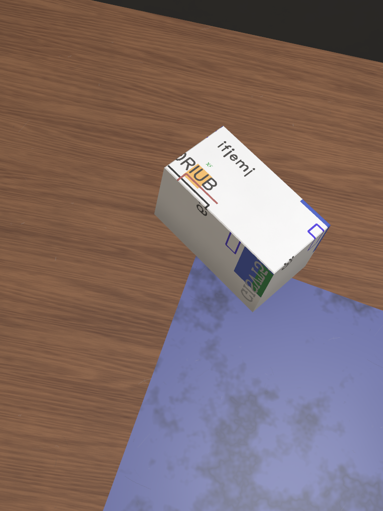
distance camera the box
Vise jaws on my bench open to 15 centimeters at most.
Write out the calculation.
True size ≈ 14.0 cm
Opposite edges: (179, 156), (296, 273)
Size in the image = sqrt((296 - 179)^2 + (273 - 156)^2) = 165 px
Focal length ≈ 770 px
Depth = focal length * true size / size in the image = 770 * 14.0 / 165 = 65.3 cm
